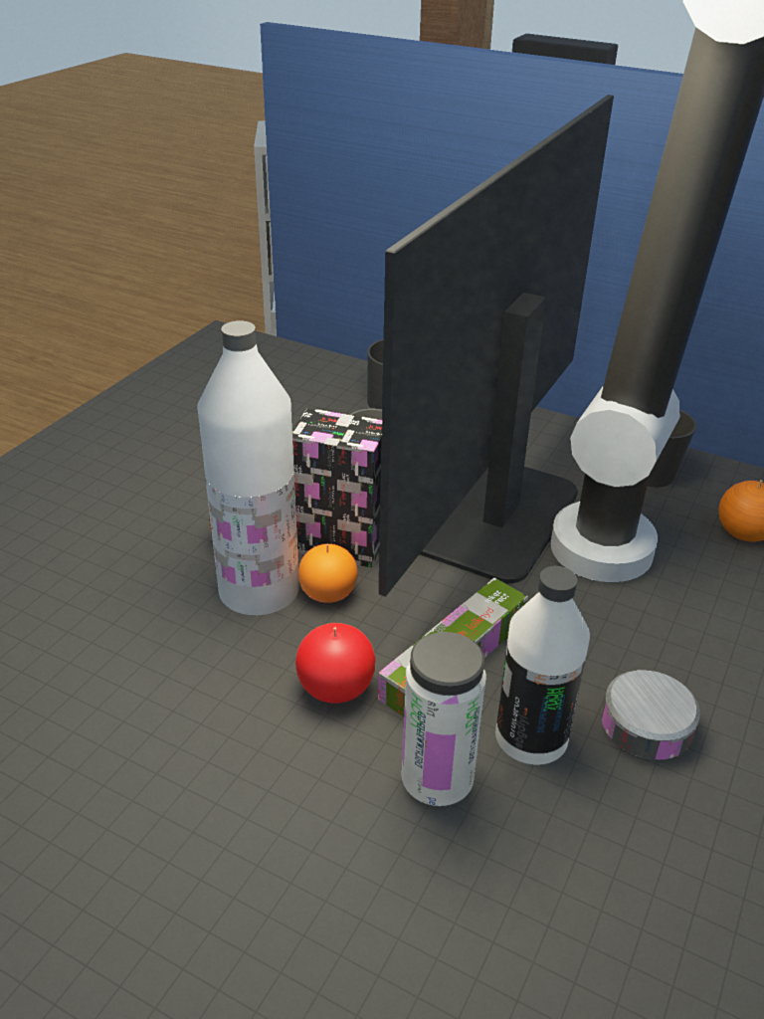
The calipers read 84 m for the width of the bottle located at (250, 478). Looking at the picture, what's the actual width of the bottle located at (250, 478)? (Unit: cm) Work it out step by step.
84 m can't be right, so I'll go by the picture.
Depth ~ 91.6 cm
Endpoints: (205, 470), (292, 466)
Span in the image = sqrt((292 - 205)**2 + (470 - 466)**2) = 87 px
Focal length ~ 940 px
Physical span = depth * span in the image / focal length = 91.6 * 87 / 940 = 8.5 cm
